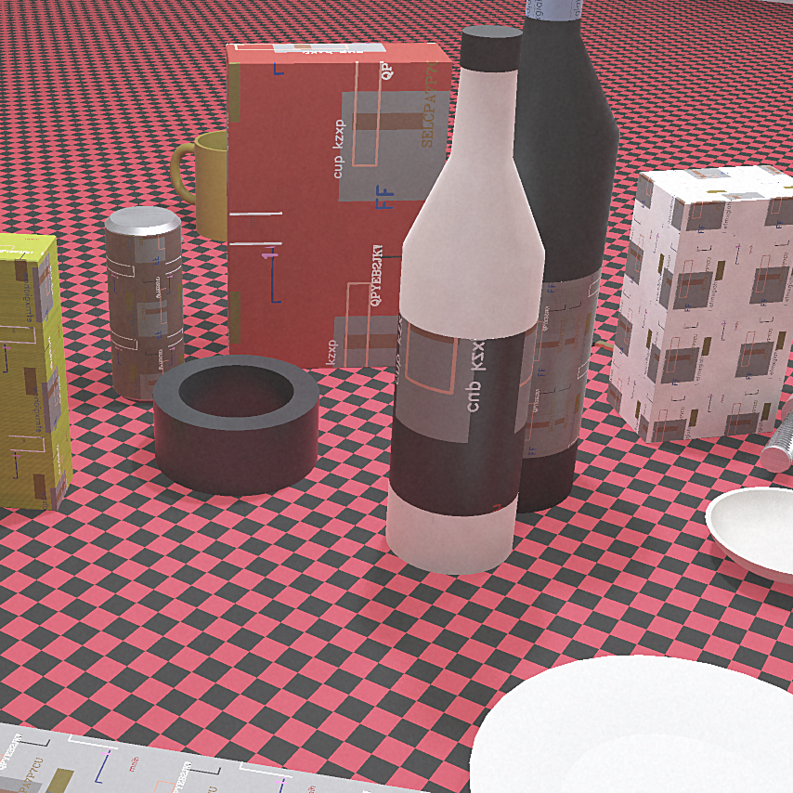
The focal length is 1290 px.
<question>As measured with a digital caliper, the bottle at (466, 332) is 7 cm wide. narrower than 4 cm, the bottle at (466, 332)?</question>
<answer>nope</answer>
